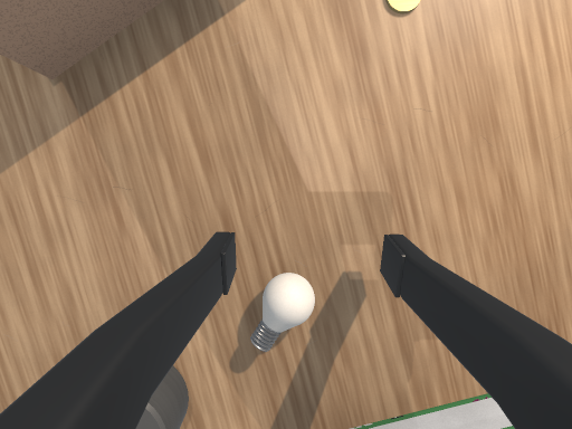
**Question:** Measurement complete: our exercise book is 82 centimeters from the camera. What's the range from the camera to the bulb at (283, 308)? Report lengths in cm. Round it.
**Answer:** The bulb at (283, 308) sits about 14 centimeters away.

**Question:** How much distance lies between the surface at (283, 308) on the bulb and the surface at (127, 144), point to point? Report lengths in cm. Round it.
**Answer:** ~12 centimeters

